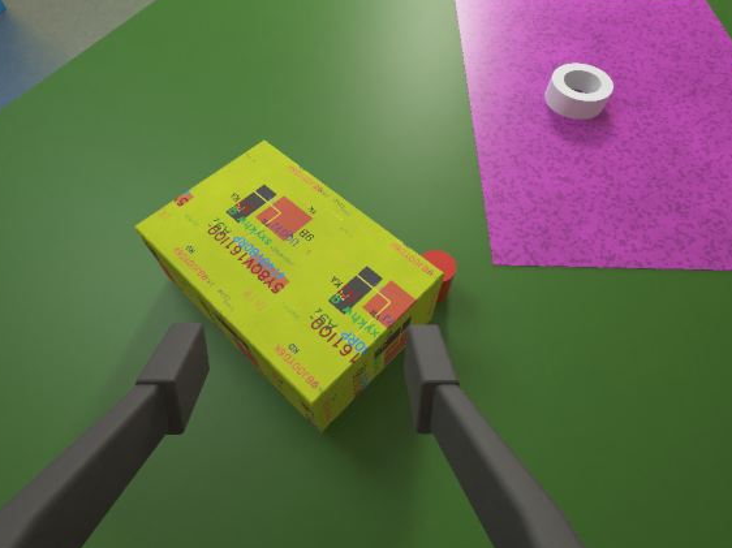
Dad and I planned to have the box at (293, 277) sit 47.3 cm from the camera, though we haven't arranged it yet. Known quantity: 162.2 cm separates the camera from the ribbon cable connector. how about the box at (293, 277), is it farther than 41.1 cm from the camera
Nope
